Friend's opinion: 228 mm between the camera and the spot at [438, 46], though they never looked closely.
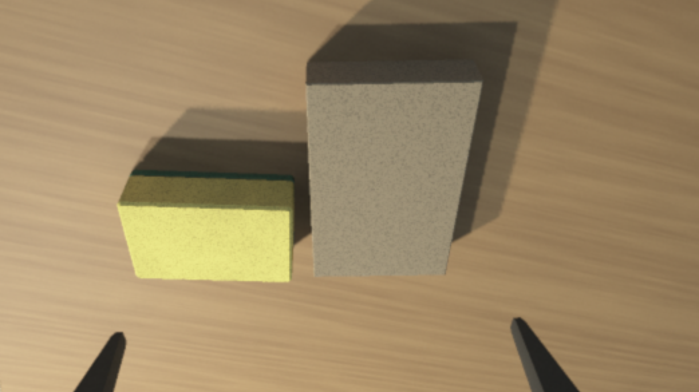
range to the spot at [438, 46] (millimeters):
315
